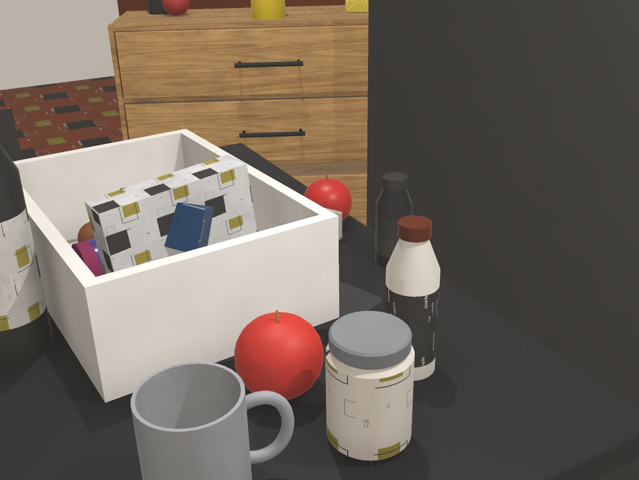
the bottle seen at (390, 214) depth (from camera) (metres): 0.87
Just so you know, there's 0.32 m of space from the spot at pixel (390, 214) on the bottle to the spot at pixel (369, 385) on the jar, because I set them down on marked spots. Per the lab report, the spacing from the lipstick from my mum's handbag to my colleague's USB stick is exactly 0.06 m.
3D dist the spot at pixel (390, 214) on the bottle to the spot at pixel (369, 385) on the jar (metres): 0.32
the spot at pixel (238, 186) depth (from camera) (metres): 0.72
